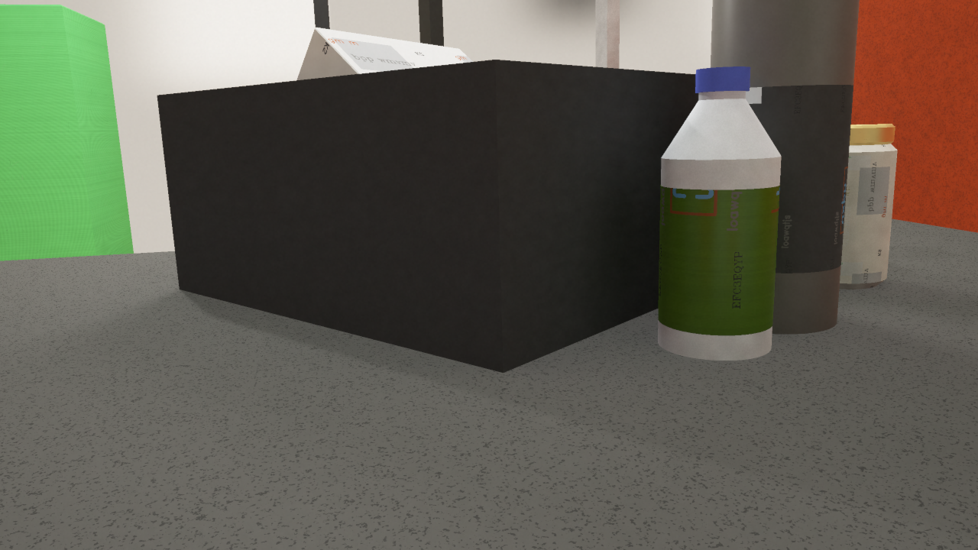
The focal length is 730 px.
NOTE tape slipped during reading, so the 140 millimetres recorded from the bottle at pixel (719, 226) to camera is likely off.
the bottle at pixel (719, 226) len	165 millimetres
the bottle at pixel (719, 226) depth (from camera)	407 millimetres
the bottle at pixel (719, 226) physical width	65 millimetres
